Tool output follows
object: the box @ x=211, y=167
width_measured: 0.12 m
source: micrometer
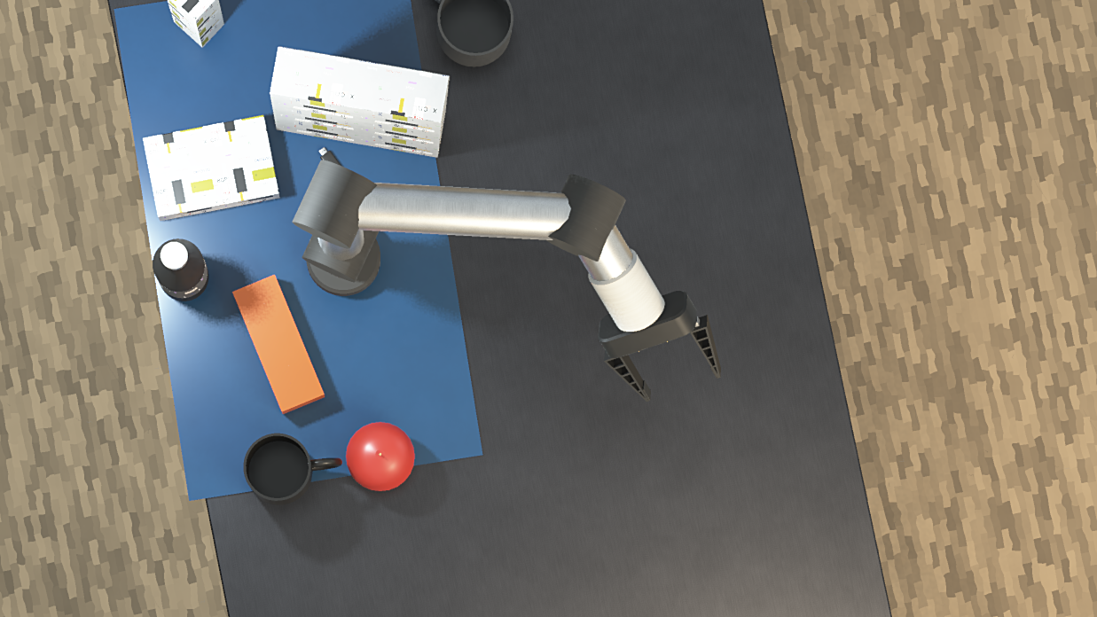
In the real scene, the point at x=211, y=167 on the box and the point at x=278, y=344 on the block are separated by 0.27 m, point to point.
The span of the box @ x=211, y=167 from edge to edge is 0.12 m.
